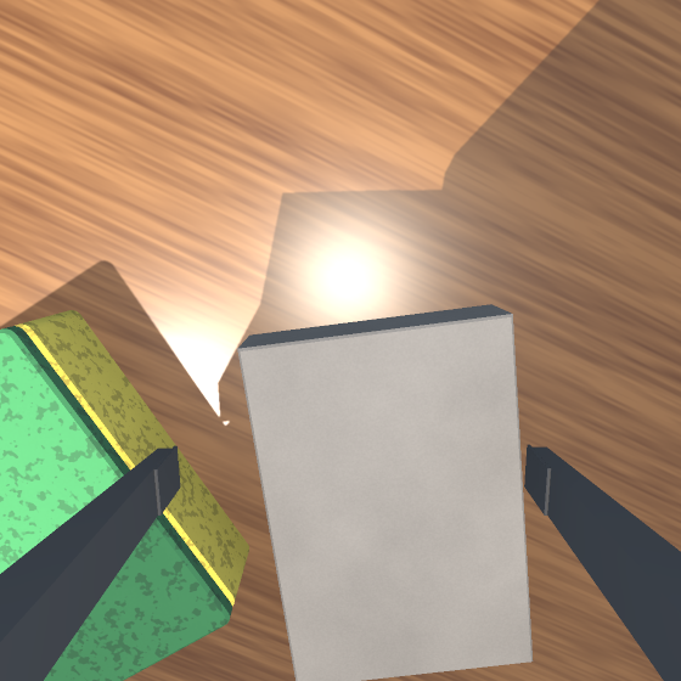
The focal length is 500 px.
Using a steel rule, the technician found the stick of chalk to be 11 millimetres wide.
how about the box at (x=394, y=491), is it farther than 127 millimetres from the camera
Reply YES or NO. YES
